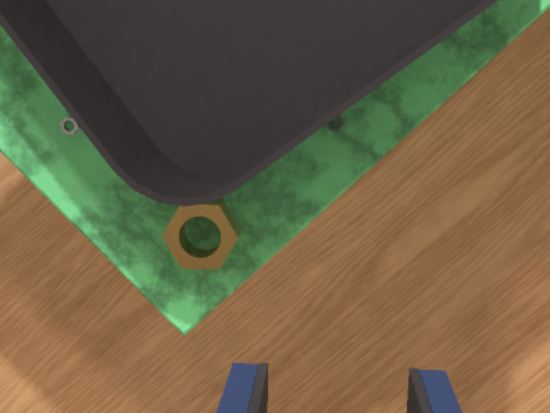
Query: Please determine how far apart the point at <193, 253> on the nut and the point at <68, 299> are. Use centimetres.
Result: 75.7
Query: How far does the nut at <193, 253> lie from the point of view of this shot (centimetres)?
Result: 45.3
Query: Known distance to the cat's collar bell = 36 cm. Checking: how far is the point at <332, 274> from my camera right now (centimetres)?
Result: 112.3
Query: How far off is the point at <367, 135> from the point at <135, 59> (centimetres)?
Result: 14.1
